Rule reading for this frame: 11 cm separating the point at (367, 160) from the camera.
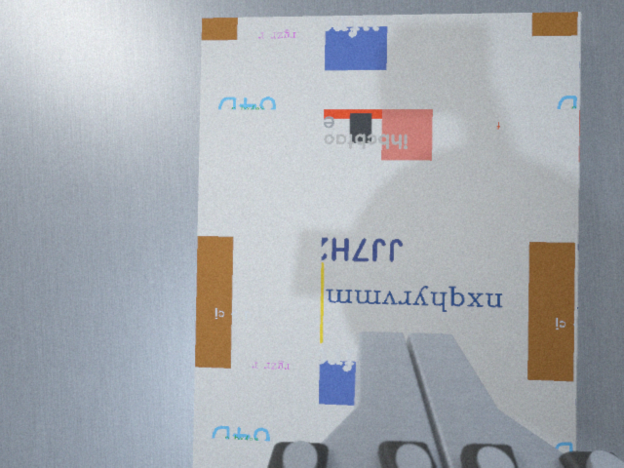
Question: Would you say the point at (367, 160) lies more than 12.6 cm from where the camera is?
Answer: No.

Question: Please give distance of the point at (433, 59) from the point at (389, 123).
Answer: 2.3 cm.

